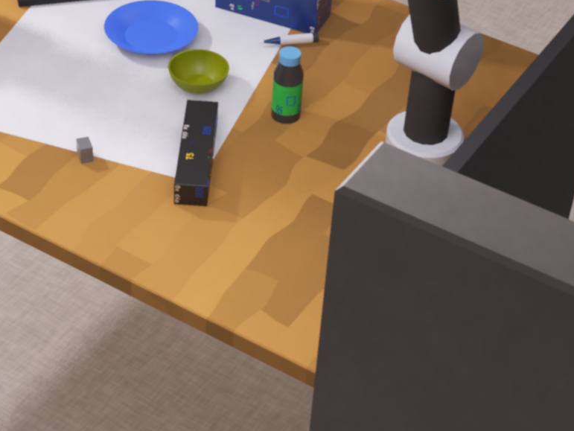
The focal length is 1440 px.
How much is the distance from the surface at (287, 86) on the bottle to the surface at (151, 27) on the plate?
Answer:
30.9 centimeters
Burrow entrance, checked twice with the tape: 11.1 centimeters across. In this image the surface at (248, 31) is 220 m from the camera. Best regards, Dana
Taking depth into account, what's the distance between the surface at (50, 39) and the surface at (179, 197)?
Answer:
42.6 centimeters
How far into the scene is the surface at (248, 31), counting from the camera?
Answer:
I think there's been a mix-up: it looks like 223.3 centimeters, not 220 m.
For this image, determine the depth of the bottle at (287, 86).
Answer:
202.3 centimeters
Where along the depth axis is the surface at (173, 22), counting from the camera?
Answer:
222.8 centimeters
